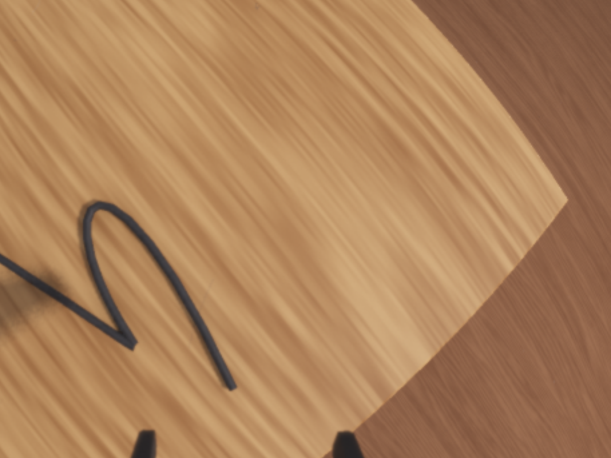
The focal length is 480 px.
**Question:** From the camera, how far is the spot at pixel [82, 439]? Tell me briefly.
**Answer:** Somewhere near 17.9 centimetres.

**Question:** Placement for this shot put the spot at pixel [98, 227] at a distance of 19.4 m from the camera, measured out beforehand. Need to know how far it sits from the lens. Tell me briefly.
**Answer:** That 19.4 m doesn't fit this picture. I'd estimate 19.4 centimetres.

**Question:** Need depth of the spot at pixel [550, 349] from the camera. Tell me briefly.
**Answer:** The camera is 105.6 centimetres from the spot at pixel [550, 349].

